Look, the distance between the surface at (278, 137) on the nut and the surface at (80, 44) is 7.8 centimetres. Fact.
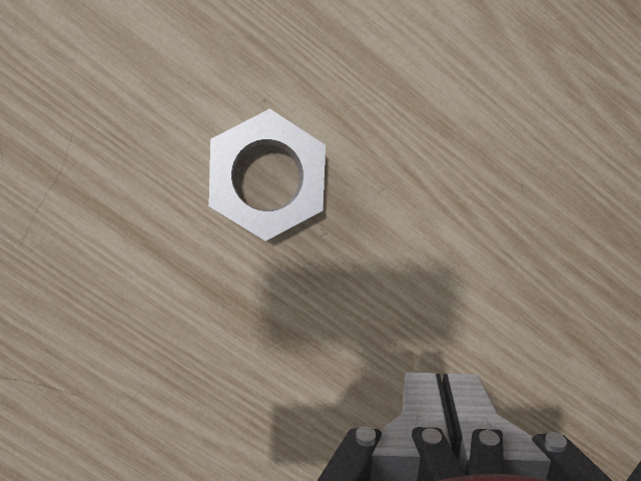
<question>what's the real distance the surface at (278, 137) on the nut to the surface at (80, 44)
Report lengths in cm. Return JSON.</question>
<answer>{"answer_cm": 7.8}</answer>
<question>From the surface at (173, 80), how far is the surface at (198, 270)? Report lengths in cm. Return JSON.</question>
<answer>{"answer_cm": 6.8}</answer>
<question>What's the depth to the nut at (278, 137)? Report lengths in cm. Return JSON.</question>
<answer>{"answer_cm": 18.5}</answer>
